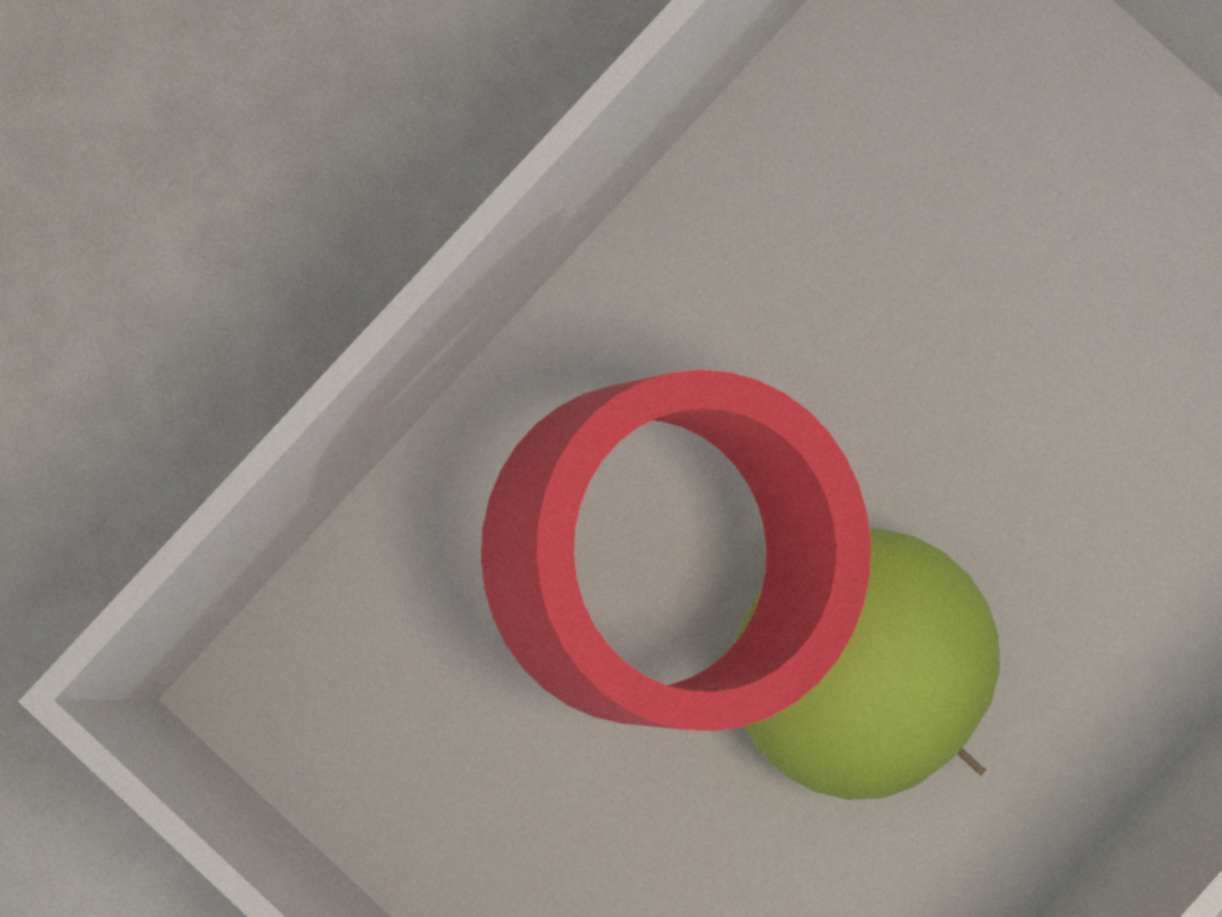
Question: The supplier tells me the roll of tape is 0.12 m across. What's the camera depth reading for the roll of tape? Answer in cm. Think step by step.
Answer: Physical size = 12.0 cm (given)
Edges: (481, 549), (870, 549)
Size in pixels = 870 − 481 = 389 px
Focal length ≈ 2870 px
Depth = focal length × physical size / size in pixels = 2870 × 12.0 / 389 = 88.5 cm
